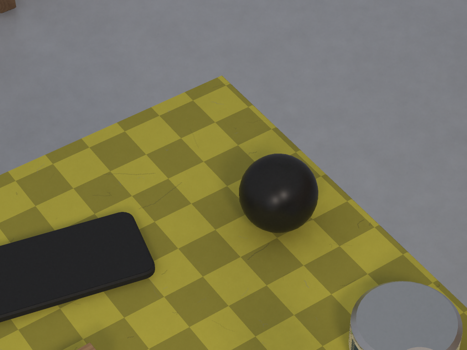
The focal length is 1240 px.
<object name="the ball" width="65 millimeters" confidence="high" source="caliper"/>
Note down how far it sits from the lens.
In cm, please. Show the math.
Real size ≈ 6.5 cm (from the question)
Edges: (239, 193), (318, 193)
Apparent size = 318 − 239 = 79 px
Distance = focal length × real size ÷ apparent size = 1240 × 6.5 ÷ 79 = 102.0 cm
